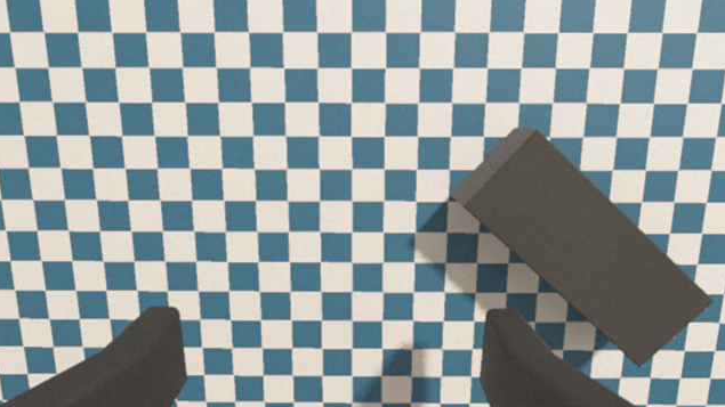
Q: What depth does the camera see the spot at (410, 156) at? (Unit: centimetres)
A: ~13.7 cm.
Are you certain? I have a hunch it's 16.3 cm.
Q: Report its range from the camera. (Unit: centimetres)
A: ~13.7 cm.
